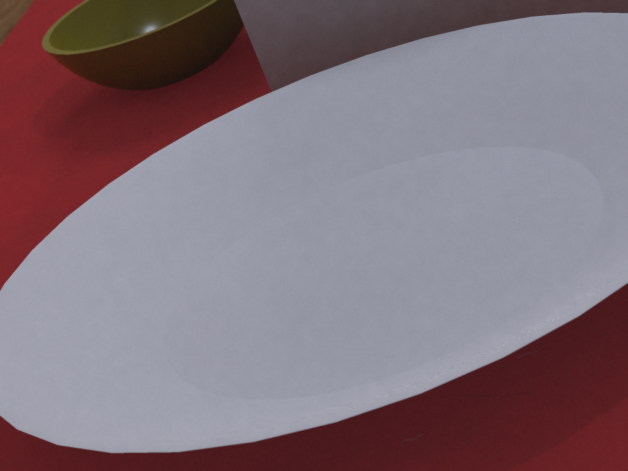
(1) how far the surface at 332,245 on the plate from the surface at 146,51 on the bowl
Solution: 191 millimetres
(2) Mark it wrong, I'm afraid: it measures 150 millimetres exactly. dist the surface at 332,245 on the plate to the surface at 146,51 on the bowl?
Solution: 150 millimetres
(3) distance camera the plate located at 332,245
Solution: 407 millimetres
